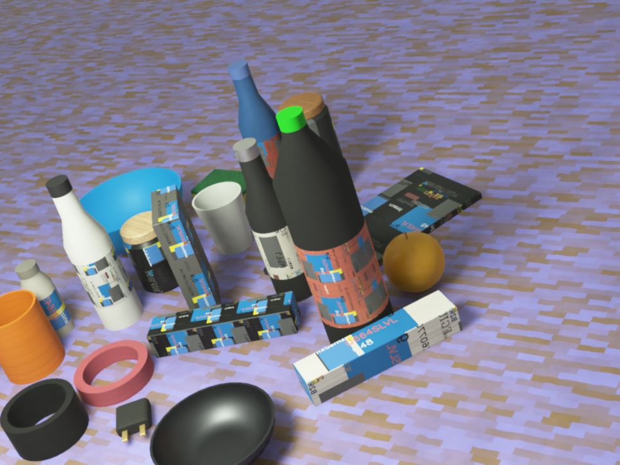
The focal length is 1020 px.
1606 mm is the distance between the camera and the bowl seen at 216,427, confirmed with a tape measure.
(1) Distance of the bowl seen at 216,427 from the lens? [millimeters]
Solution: 1606
